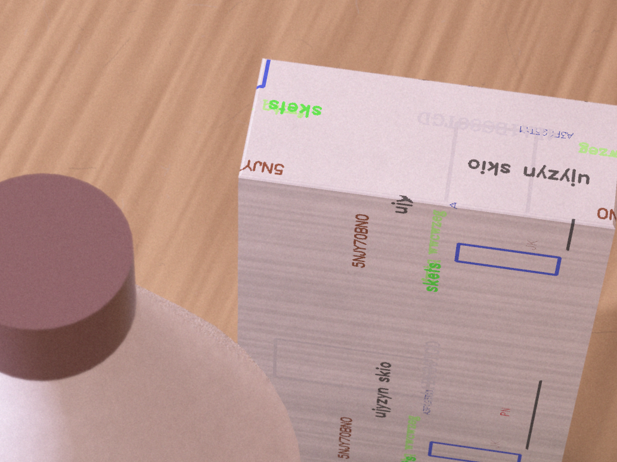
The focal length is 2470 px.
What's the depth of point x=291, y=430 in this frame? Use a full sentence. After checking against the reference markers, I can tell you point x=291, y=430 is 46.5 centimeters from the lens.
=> In camera coordinates, point x=291, y=430 has a depth of 46.5 centimeters.
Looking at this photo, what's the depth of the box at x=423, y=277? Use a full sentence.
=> The z-distance from the camera to the box at x=423, y=277 is 60.7 centimeters.
